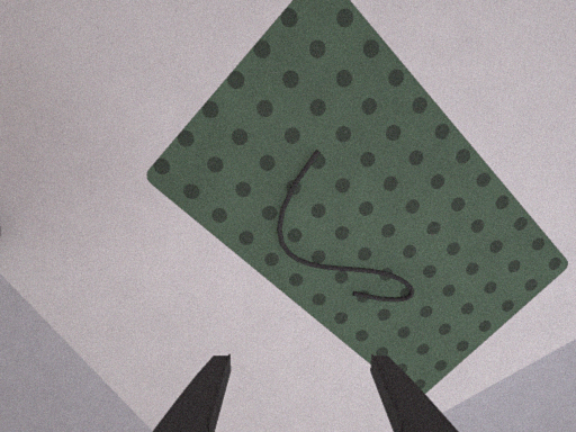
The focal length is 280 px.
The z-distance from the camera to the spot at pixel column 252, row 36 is 12.6 inches.
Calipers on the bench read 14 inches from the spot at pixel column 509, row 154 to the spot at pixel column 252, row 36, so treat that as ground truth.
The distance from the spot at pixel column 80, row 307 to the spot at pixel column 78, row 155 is 7.8 inches.
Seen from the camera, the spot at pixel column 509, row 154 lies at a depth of 14.6 inches.
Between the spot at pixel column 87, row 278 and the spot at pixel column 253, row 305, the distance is 8.5 inches.
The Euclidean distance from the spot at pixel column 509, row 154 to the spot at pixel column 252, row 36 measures 14 inches.
